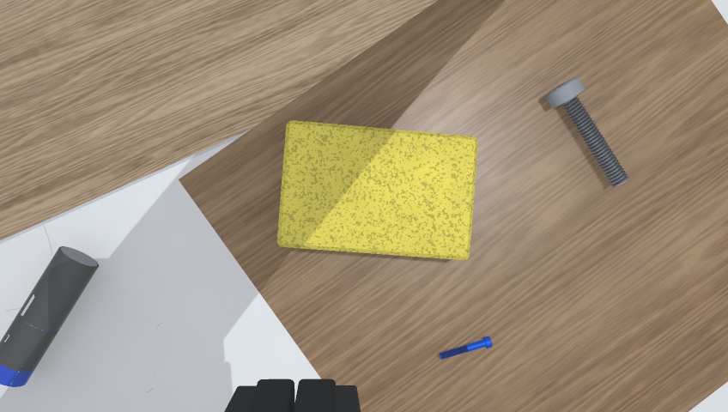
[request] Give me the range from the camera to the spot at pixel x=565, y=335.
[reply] About 31.8 centimetres
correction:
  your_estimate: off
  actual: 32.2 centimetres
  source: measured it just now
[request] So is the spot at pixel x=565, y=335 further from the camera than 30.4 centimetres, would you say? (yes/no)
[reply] Yes
